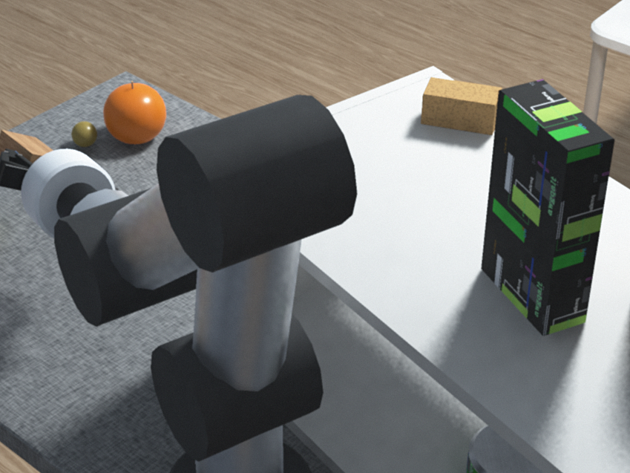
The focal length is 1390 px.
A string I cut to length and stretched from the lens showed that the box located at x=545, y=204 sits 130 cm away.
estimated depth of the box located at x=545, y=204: 130 cm.
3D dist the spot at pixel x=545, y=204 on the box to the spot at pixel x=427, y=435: 42.8 cm.
